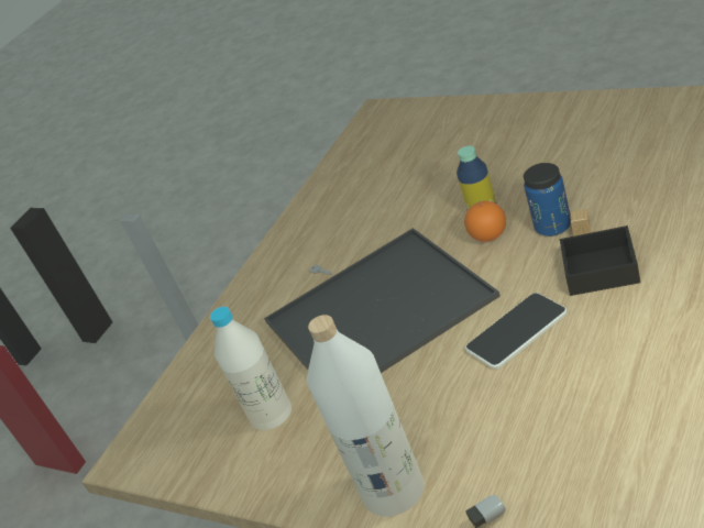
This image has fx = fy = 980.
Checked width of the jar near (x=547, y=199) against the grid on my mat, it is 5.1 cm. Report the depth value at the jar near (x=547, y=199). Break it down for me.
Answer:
Real span ≈ 5.1 cm (from the question)
Endpoints: (528, 204), (565, 195)
Span in pixels = √((565 - 528)² + (204 - 195)²) = 38 px
Distance = focal length · real span / span in pixels = 980 · 5.1 / 38 = 131.5 cm
